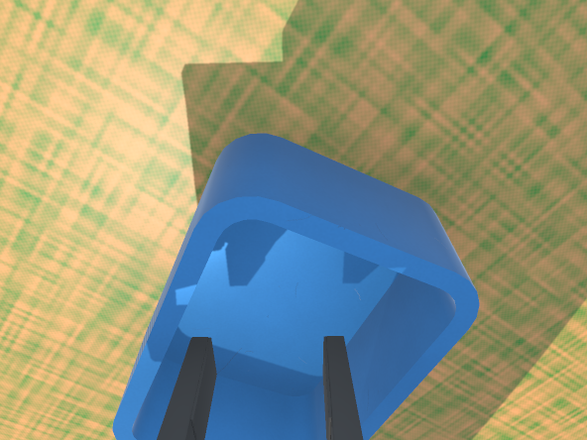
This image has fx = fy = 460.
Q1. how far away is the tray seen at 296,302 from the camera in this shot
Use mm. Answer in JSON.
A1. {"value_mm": 162}

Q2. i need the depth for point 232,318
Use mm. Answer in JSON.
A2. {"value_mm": 165}

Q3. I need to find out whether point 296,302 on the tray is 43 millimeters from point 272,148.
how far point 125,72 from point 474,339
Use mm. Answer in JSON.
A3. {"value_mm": 151}

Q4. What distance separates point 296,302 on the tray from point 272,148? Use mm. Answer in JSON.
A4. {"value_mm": 61}

